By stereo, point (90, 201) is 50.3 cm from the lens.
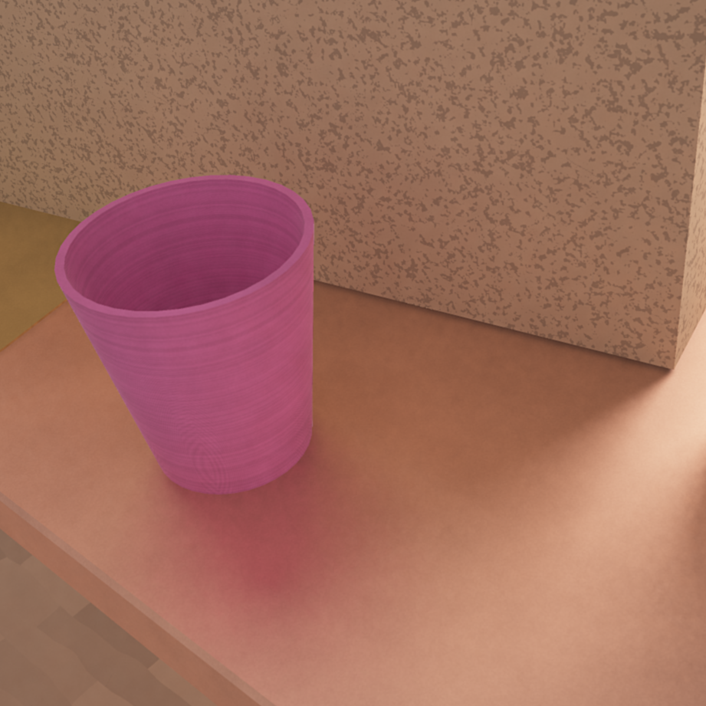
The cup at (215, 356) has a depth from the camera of 30.6 cm.
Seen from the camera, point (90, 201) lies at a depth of 50.3 cm.
